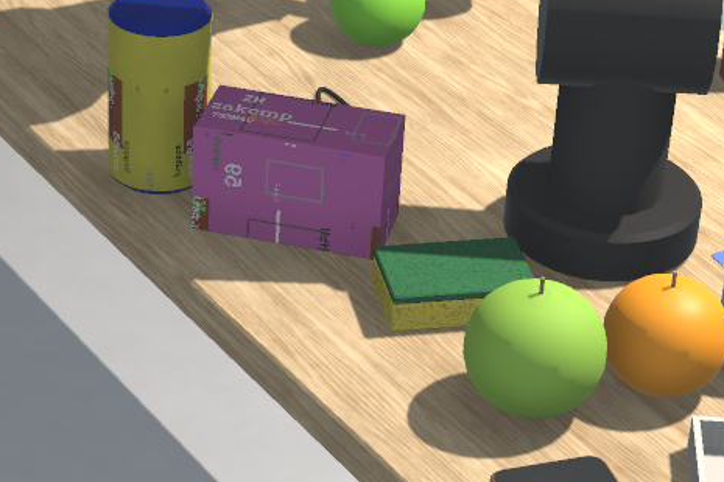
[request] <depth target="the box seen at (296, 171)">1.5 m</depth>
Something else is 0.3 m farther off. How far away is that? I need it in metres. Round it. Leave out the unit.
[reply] 1.8
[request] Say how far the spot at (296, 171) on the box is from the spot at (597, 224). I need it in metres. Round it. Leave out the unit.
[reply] 0.2
